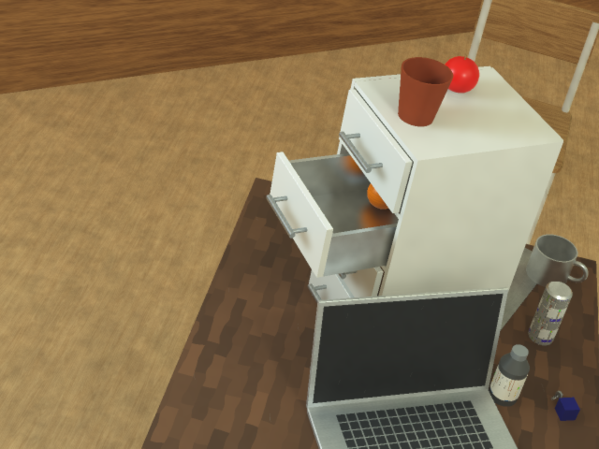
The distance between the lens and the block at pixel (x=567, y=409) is 1.94 m.
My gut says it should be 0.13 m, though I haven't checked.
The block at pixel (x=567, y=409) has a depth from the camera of 1.94 m.
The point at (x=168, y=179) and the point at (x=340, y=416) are 2.18 m apart.
